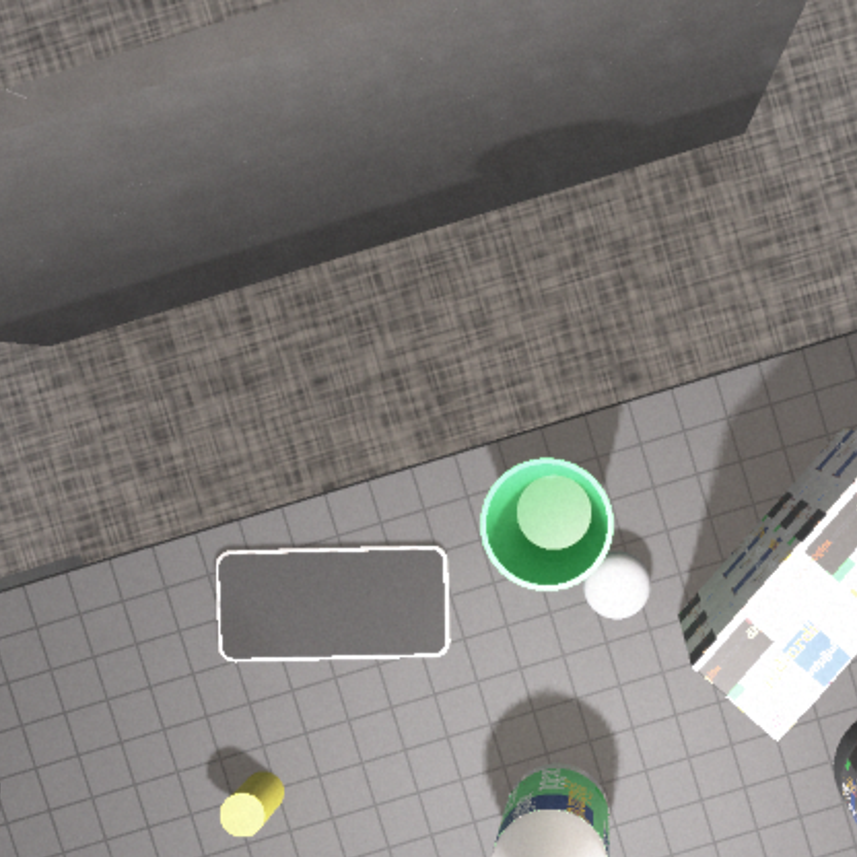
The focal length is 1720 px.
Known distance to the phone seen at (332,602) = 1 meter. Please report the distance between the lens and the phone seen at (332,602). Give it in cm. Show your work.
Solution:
Distance = 100.0 cm (from the question)
There's nothing to calculate: the depth is 100.0 cm.
